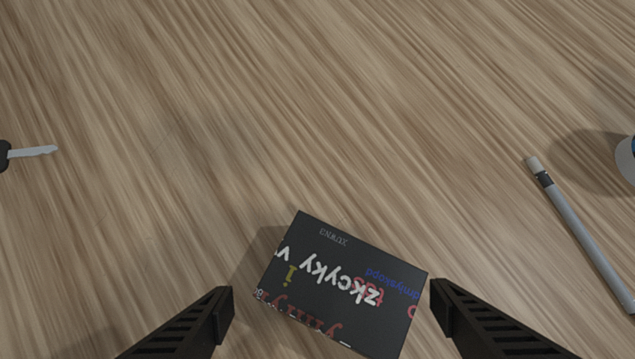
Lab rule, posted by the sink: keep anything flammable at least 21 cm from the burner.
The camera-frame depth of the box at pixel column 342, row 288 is 19.5 cm.
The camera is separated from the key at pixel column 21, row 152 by 24.9 cm.
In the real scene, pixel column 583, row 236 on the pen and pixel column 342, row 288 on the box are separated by 17.4 cm, point to point.
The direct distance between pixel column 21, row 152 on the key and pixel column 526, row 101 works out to 38.2 cm.
